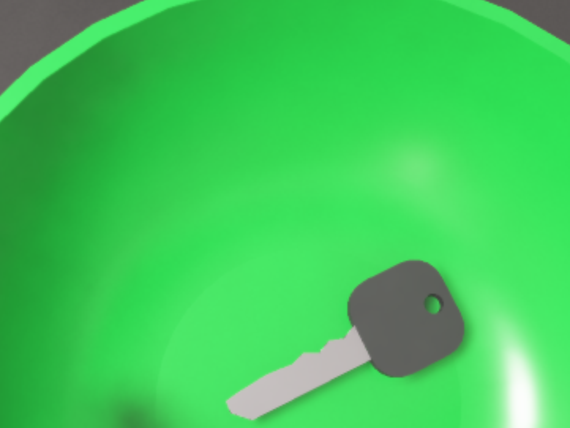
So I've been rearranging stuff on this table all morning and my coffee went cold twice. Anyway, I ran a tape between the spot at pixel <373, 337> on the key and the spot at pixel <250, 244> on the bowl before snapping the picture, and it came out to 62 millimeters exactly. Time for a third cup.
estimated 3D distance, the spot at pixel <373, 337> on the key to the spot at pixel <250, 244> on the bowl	62 millimeters
